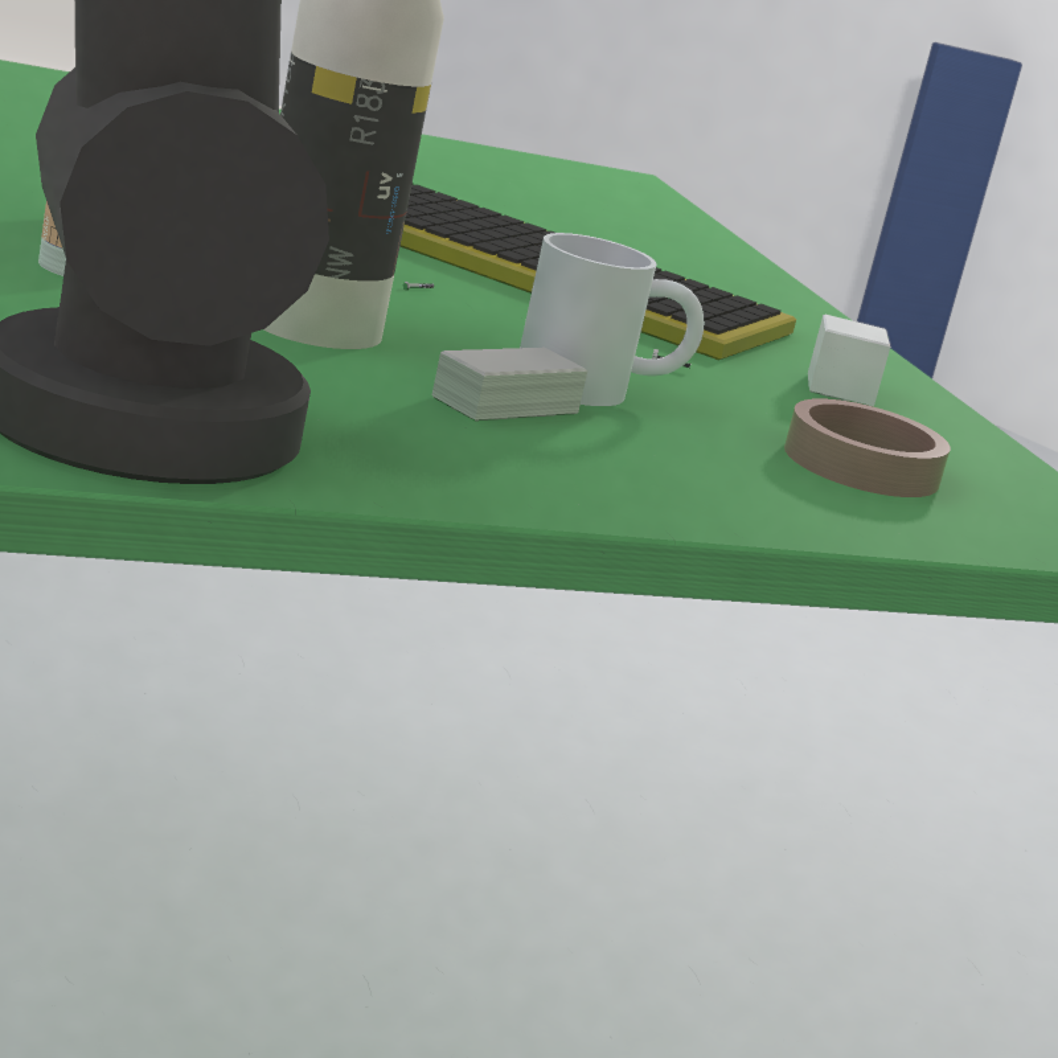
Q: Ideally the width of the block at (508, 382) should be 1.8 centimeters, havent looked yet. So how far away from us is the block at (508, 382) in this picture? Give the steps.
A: True size ~ 3.9 cm
Edge pixels: (508, 349), (510, 418)
Size in pixels = sqrt((510 - 508)**2 + (418 - 349)**2) = 69 px
Focal length ~ 2010 px
Distance = focal length * true size / size in pixels = 2010 * 3.9 / 69 = 113.6 cm
